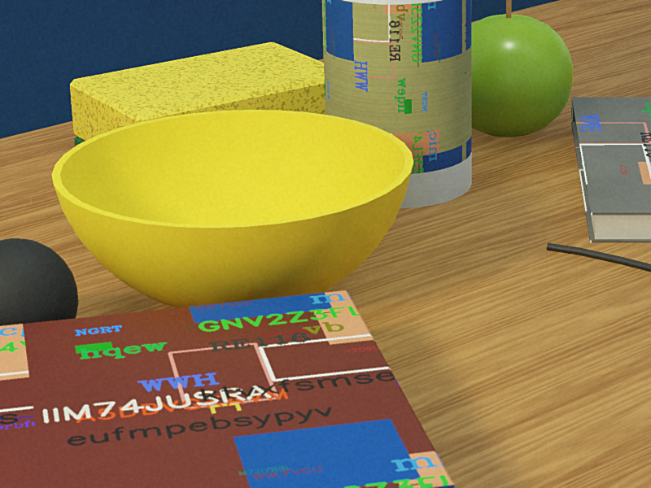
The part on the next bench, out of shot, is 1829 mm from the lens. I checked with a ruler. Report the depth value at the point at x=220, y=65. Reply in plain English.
Seen from the camera, the point at x=220, y=65 lies at a depth of 870 mm.

